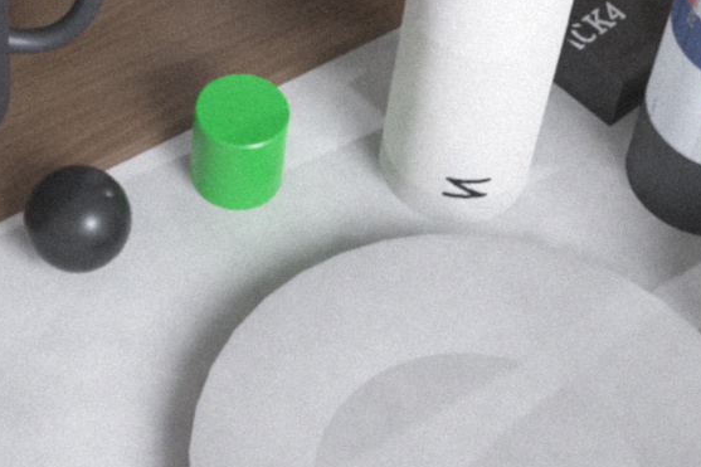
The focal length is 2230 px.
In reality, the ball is 3.8 centimetres wide.
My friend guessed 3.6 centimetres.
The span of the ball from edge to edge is 3.8 centimetres.
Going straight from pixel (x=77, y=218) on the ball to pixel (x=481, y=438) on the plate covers 16 centimetres.
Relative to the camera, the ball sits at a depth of 79.6 centimetres.
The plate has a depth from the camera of 77.5 centimetres.
